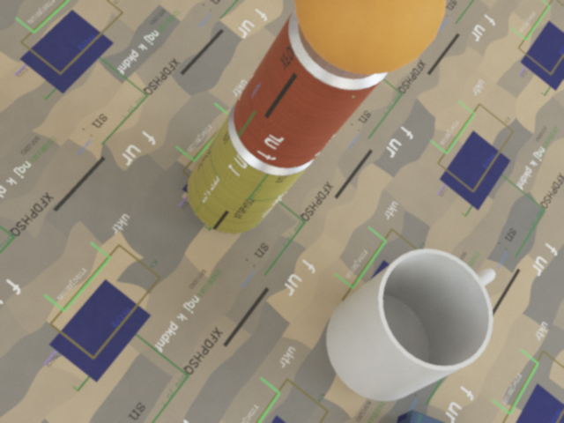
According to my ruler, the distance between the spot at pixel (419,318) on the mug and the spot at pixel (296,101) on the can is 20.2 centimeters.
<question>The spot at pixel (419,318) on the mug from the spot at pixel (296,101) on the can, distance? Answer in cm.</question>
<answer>20.2 centimeters</answer>
